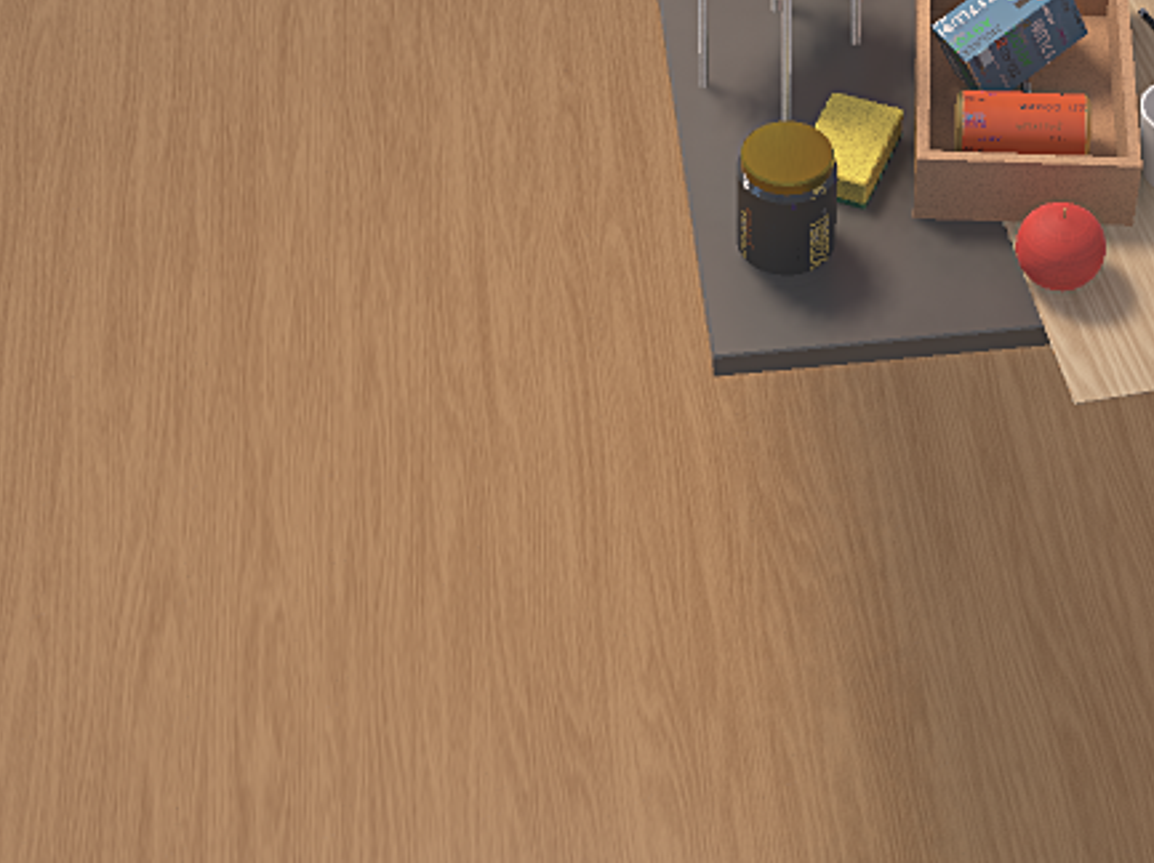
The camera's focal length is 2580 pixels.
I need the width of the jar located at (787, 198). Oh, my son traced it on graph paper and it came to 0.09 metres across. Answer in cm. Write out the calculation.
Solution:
Physical span ~ 9.0 cm, as given
No estimate is needed, so the answer is 9.0 cm.
